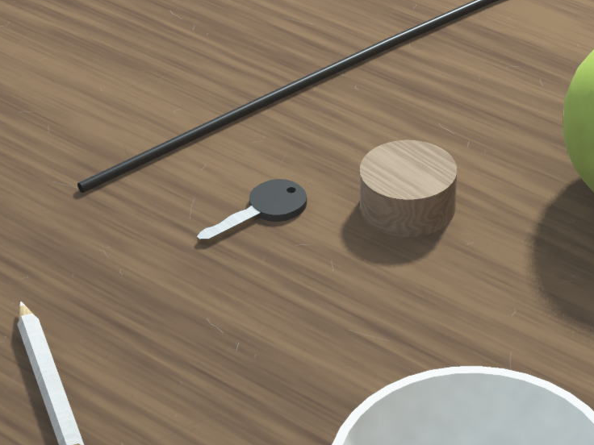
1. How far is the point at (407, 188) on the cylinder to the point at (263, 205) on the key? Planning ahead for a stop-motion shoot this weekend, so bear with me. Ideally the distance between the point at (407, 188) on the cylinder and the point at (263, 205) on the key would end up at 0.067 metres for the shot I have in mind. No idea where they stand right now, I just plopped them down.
0.064 metres.
